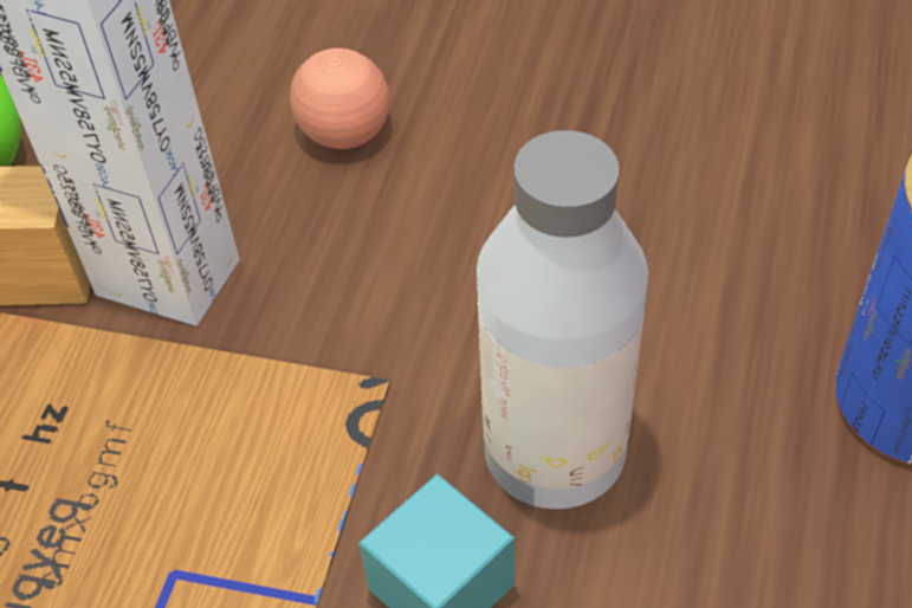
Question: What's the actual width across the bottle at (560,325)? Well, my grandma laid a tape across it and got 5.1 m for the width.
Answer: Roughly 5.1 centimeters. The 5.1 m figure must have the wrong number or unit.

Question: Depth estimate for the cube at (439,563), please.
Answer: approx. 42.6 centimeters

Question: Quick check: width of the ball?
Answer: approx. 4.1 centimeters

